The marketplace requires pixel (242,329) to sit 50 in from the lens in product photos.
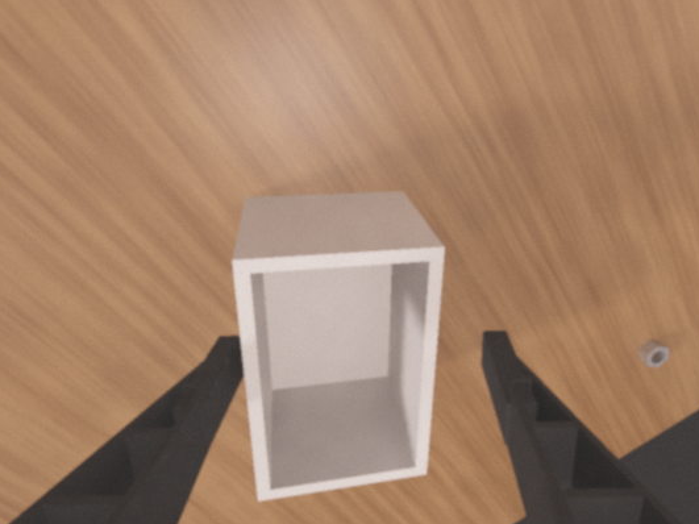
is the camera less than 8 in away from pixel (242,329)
yes

